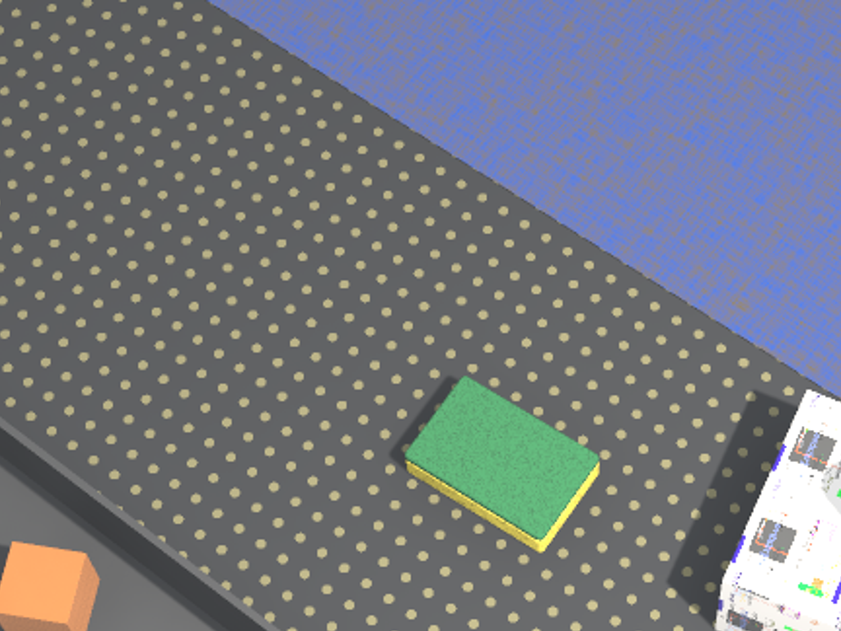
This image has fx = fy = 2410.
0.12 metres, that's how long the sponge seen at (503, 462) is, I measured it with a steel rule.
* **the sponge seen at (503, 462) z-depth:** 1.68 metres.
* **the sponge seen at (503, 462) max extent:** 0.12 metres.
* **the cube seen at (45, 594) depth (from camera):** 1.62 metres.
